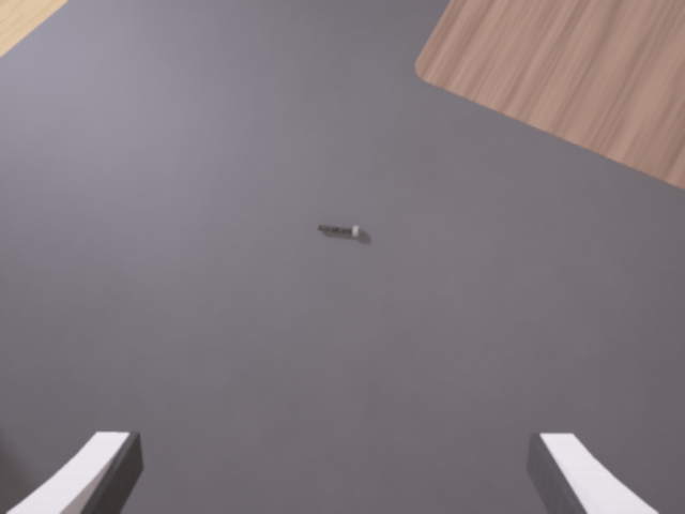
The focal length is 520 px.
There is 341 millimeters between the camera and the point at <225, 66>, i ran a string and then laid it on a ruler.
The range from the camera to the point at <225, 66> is 341 millimeters.
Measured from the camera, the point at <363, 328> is 290 millimeters away.
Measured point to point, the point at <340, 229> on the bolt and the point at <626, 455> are 186 millimeters apart.
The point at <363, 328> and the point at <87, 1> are 309 millimeters apart.
